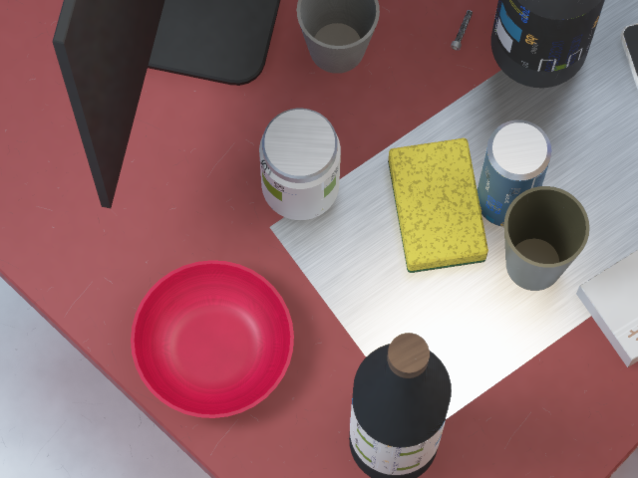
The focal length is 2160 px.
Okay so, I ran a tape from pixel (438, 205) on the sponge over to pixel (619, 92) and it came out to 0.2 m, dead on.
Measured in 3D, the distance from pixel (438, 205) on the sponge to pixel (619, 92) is 0.2 m.
